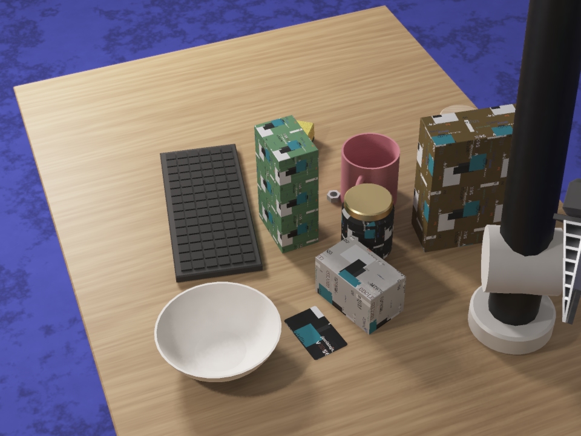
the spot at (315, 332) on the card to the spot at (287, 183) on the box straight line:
0.22 metres
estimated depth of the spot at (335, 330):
1.37 metres
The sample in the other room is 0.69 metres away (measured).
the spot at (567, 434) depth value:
1.23 metres
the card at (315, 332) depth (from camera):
1.37 metres
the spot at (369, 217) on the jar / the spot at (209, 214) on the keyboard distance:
0.28 metres
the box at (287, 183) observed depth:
1.4 metres
